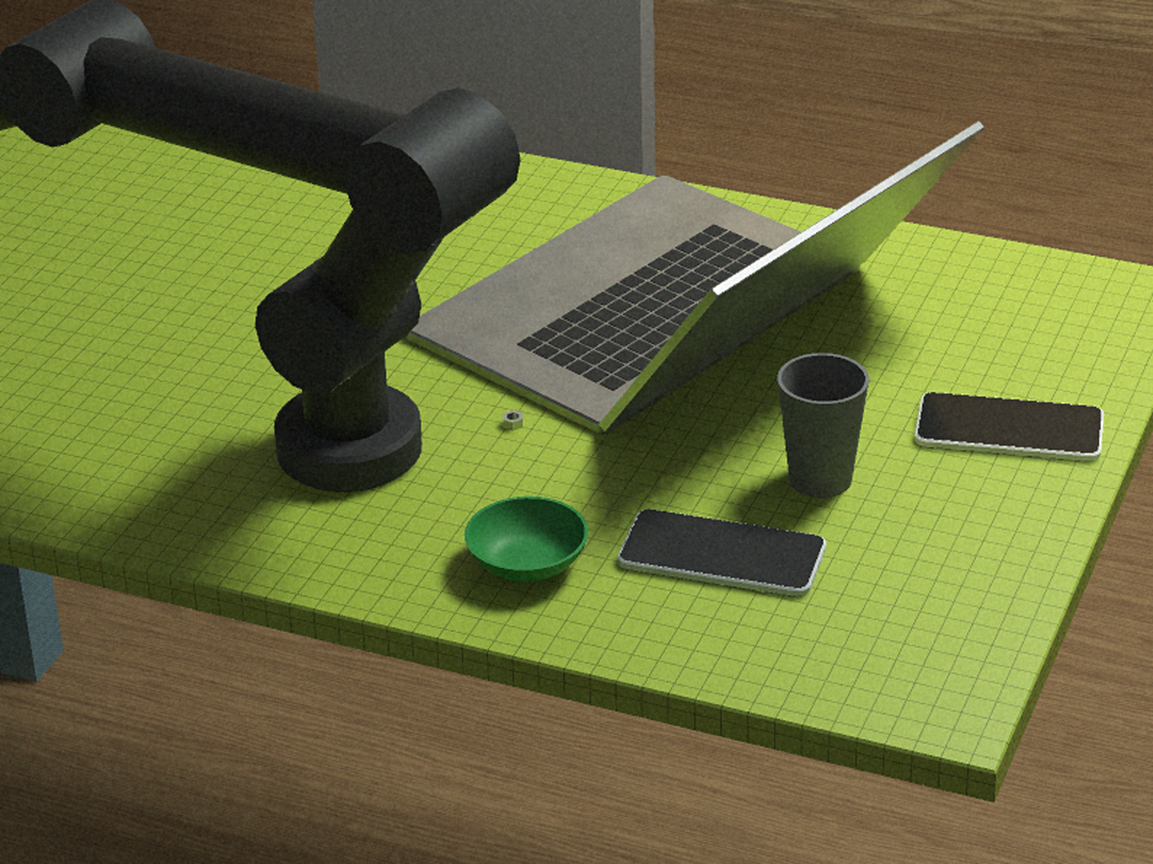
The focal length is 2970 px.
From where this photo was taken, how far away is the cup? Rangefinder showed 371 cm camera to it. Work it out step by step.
Distance ≈ 371.0 cm (your figure)
Answer: 371.0 cm
